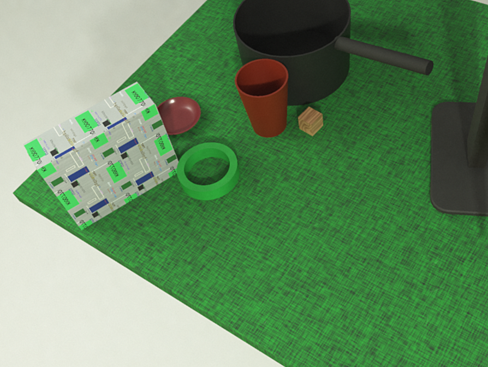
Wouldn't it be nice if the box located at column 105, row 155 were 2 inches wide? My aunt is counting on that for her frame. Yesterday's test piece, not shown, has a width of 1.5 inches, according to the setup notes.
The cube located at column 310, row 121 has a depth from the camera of 39 inches.
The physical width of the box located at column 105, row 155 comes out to 7 inches.
